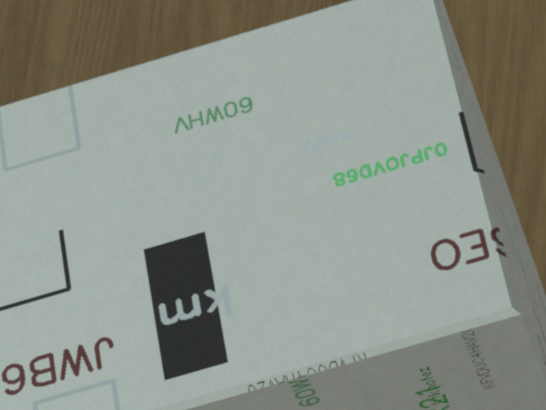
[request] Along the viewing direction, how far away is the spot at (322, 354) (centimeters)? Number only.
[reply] 31.4
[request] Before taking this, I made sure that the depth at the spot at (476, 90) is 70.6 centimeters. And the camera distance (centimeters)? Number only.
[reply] 70.6
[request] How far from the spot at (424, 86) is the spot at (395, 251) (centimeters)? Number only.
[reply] 2.4
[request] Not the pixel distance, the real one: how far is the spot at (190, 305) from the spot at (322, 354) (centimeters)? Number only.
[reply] 1.9
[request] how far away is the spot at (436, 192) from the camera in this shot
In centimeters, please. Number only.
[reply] 32.2
